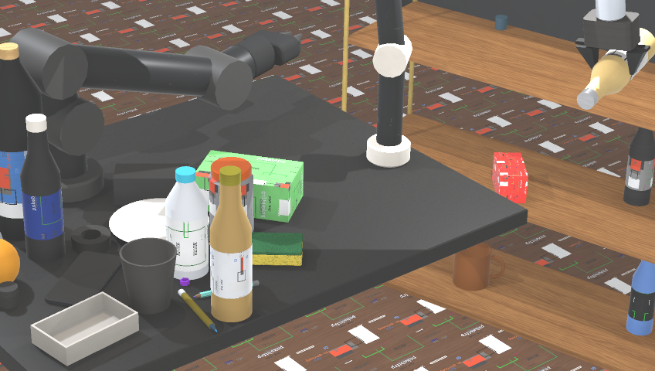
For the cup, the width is 0.07 metres.
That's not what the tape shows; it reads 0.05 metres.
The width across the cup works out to 0.05 metres.
